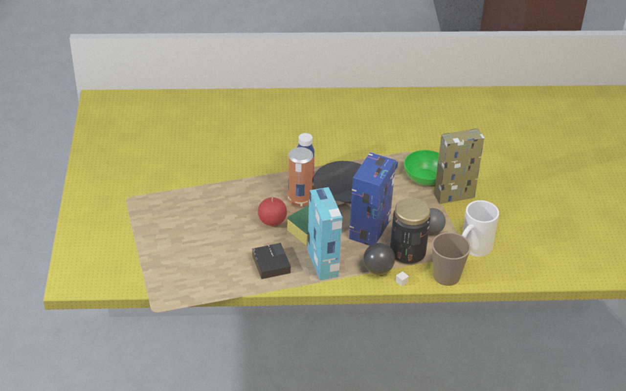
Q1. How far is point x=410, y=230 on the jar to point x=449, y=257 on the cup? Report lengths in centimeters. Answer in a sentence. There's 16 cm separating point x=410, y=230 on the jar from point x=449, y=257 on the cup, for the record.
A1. I get 16 cm.

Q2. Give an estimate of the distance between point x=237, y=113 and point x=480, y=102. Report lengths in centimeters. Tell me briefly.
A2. 85 cm

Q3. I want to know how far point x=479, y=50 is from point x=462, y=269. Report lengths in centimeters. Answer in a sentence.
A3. I get 99 cm.

